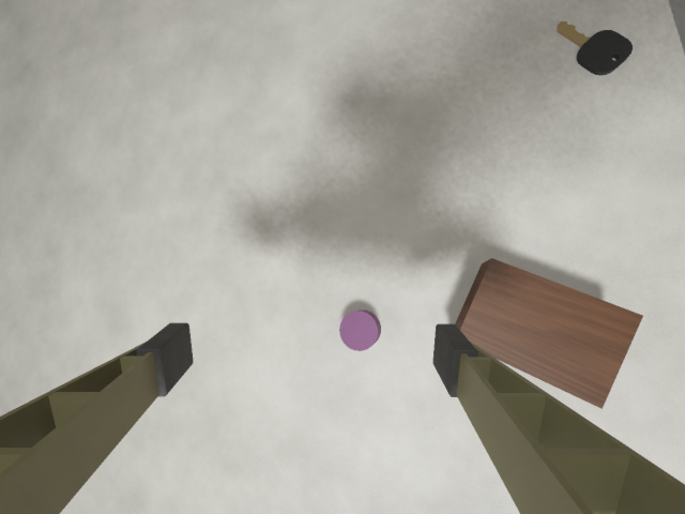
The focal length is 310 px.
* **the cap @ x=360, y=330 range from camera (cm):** 21
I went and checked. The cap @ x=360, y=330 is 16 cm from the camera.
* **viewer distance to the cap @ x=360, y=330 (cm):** 16
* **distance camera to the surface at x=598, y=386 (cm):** 11.8
